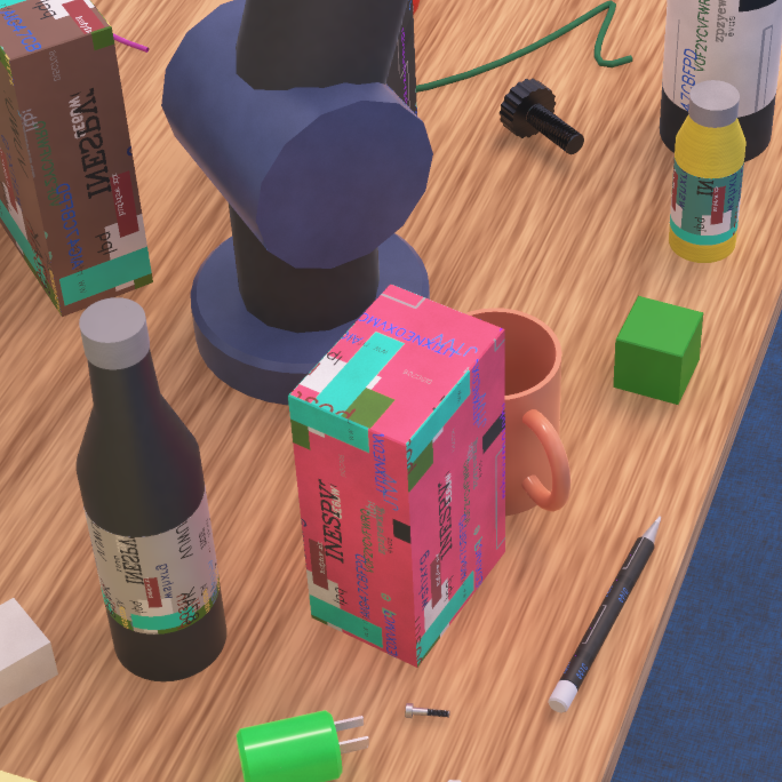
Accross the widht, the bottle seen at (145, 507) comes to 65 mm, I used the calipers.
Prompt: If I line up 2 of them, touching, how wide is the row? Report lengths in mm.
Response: 130 mm

